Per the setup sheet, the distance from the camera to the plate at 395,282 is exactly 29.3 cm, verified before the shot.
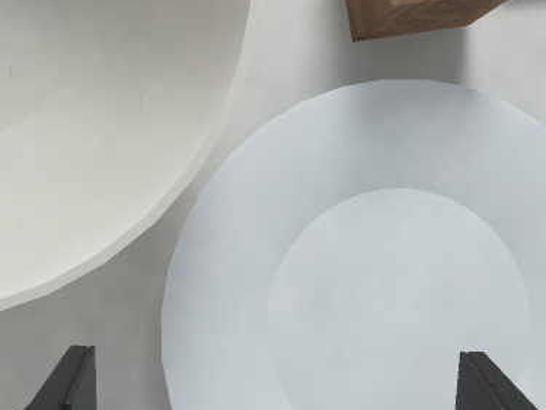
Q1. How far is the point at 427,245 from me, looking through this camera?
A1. It's 29.6 cm away.

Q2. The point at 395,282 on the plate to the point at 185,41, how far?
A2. Straight line: 11.6 cm.

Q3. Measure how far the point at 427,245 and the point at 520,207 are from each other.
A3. I get 3.7 cm.

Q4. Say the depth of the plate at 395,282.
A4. 29.3 cm from the camera.

